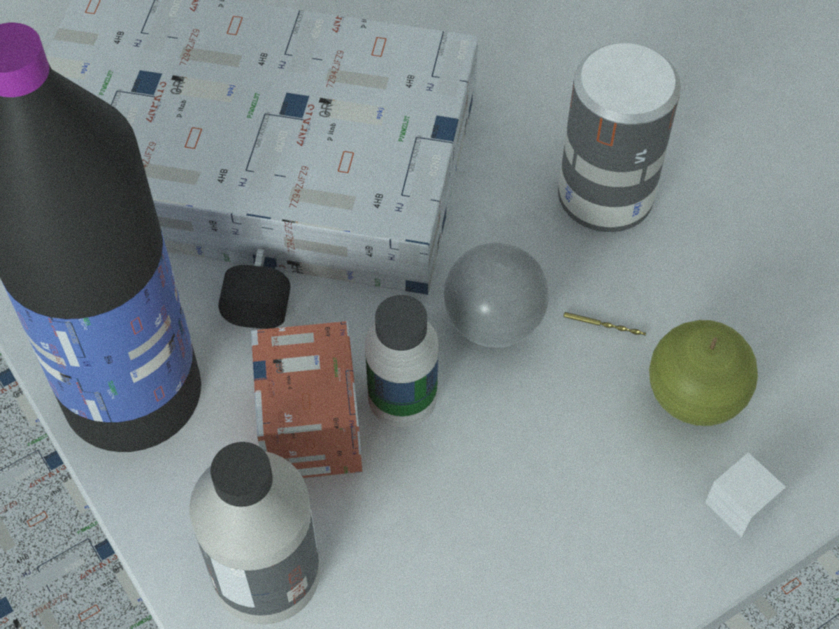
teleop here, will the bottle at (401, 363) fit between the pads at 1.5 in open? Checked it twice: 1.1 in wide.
Yes.
